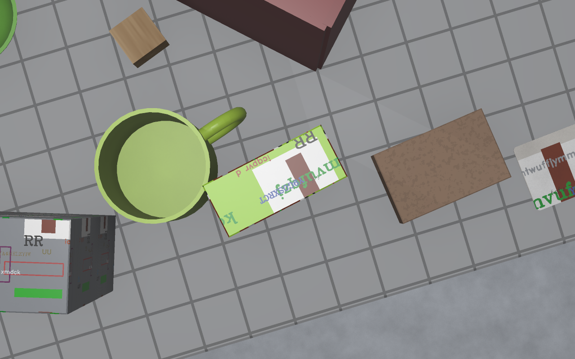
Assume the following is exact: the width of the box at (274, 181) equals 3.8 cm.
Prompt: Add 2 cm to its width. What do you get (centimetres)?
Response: 5.8 cm.

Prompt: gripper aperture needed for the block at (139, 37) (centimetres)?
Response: 3.2 cm.

